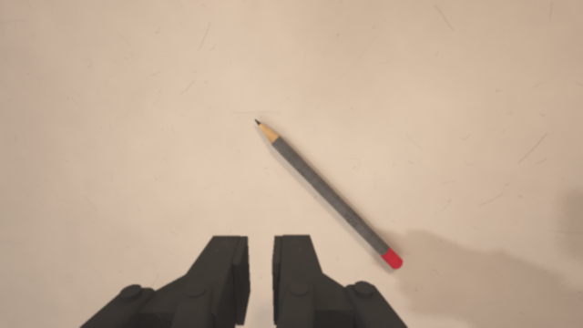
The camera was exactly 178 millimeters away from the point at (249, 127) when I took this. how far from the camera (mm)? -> 178 millimeters
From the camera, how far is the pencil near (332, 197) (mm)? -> 169 millimeters
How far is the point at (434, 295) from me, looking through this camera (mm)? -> 177 millimeters
